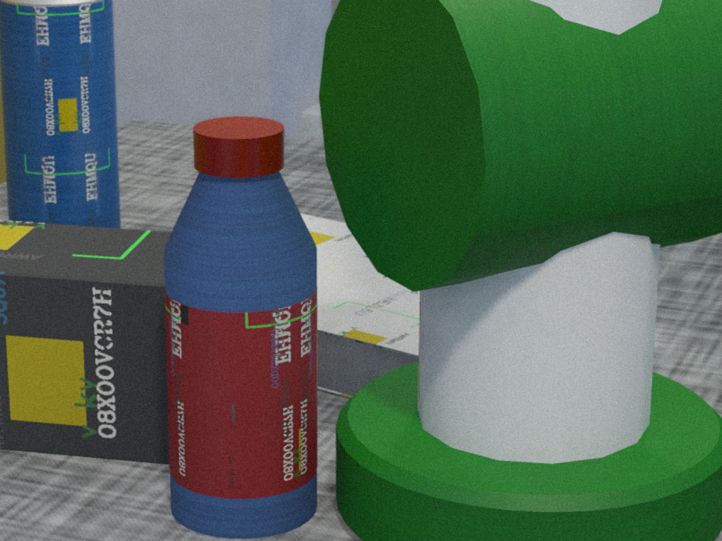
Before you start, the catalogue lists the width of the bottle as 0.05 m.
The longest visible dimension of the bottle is 0.141 m.
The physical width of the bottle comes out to 0.05 m.
